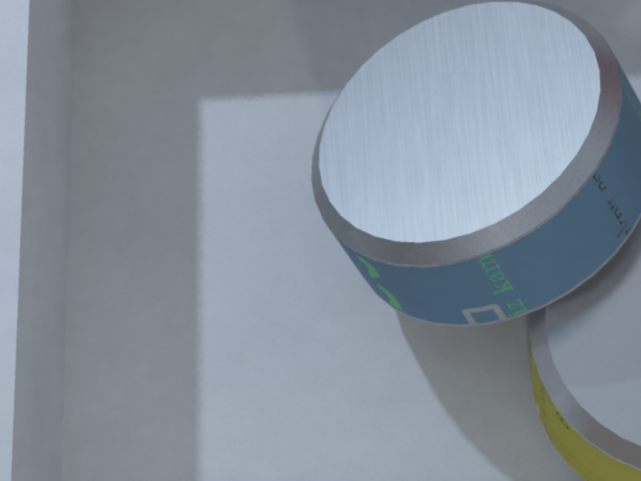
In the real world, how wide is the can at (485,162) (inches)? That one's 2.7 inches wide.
2.7 inches

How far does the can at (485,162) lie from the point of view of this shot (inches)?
24.1 inches

